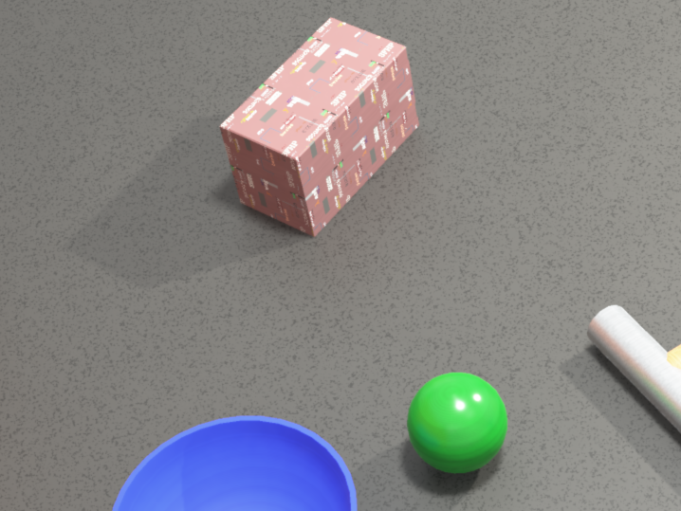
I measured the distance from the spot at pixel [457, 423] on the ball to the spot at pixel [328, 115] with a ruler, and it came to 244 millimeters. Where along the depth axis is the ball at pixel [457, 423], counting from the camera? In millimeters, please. That's 971 millimeters.
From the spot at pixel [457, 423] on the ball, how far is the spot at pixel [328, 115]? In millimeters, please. Using the given value, 244 millimeters.
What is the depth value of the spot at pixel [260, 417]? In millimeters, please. 995 millimeters from the camera.
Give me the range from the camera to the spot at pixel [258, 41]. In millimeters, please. 1288 millimeters from the camera.
